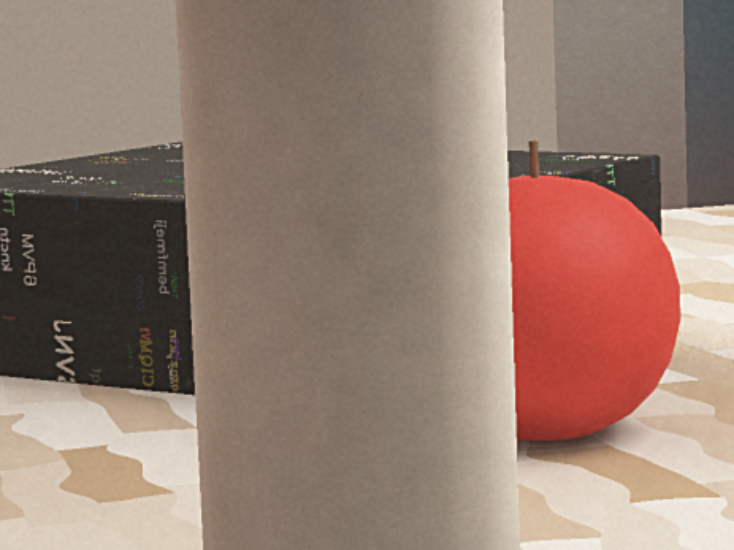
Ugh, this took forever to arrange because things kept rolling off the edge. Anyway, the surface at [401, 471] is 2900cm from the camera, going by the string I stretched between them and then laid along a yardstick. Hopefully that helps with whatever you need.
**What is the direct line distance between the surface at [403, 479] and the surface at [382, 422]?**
Approx. 0.9cm.

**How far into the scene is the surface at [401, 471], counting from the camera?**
It looks closer to 36.4cm, so I'd double-check that 2900cm.

